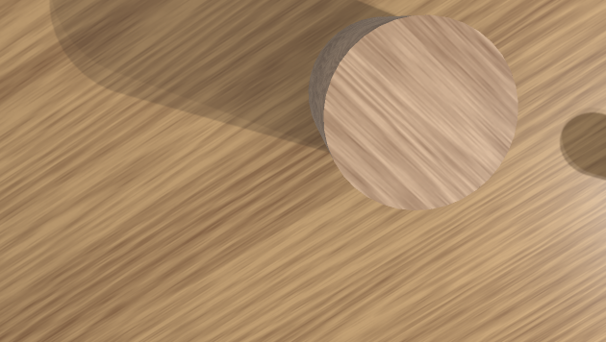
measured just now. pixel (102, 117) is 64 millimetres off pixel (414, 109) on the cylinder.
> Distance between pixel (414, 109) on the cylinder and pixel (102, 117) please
64 millimetres
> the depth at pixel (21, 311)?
130 millimetres
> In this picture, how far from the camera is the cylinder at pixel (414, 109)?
92 millimetres
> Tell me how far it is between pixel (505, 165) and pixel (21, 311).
107 millimetres
